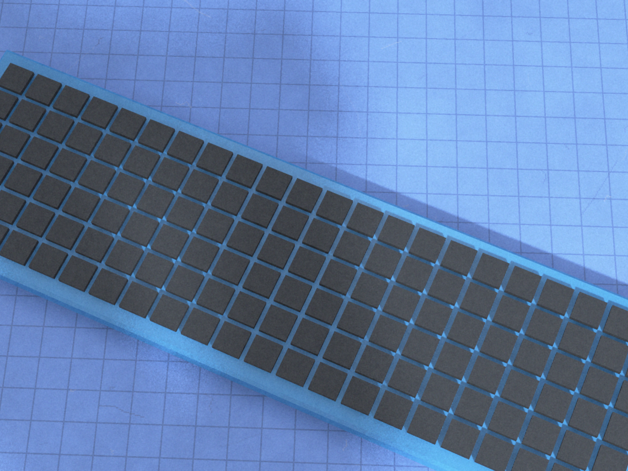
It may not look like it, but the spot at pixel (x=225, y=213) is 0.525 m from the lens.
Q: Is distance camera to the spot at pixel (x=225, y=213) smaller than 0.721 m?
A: Yes
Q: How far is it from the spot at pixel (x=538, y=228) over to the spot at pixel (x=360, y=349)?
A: 0.105 m
